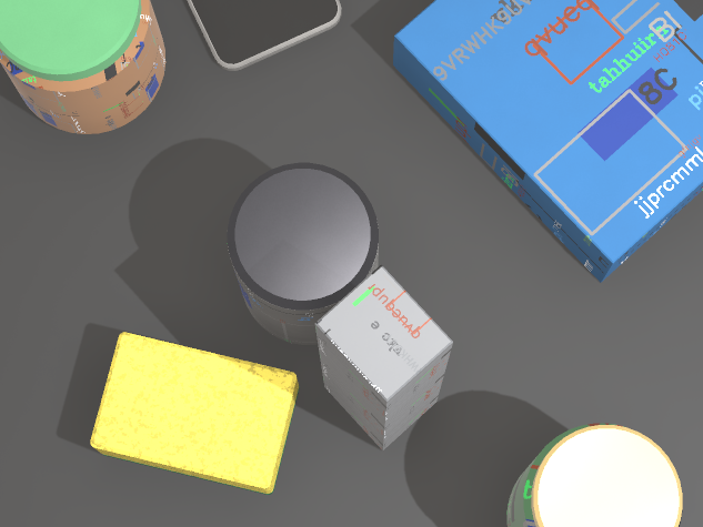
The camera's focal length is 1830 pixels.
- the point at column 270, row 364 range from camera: 38.9 inches
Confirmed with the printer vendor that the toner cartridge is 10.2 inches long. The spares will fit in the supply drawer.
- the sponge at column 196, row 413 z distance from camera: 37.1 inches
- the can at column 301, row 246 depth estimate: 35 inches
